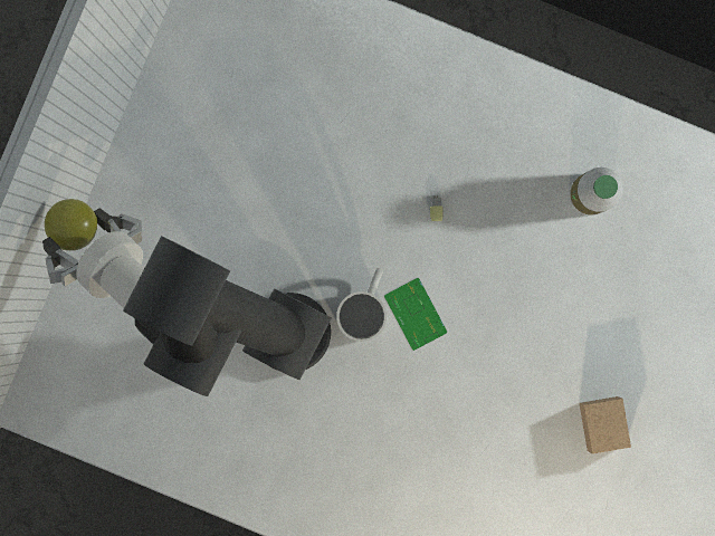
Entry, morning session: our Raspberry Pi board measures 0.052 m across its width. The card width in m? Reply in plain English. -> Something like 0.05 m.
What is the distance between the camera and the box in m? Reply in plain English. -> That's 2.77 m.
